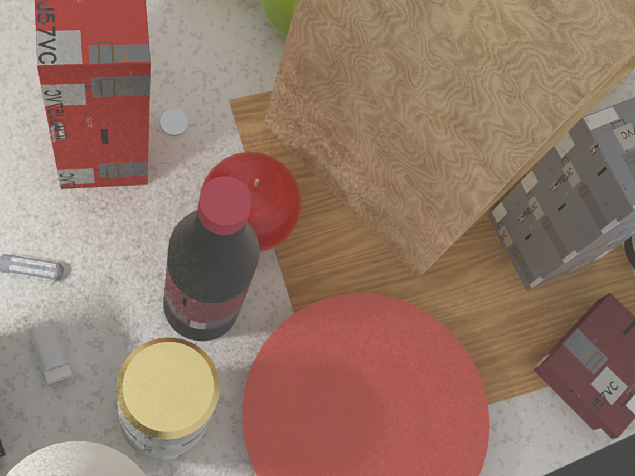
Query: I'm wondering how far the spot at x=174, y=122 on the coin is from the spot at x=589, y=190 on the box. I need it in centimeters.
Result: 34.1
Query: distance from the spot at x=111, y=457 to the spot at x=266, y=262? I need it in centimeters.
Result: 32.3
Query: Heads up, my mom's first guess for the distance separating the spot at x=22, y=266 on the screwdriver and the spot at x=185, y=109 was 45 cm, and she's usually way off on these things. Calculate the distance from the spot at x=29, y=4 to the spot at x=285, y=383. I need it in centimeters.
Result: 38.3
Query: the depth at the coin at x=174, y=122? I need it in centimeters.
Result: 84.7
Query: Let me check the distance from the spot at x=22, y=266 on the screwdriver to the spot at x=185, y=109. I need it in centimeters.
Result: 18.9
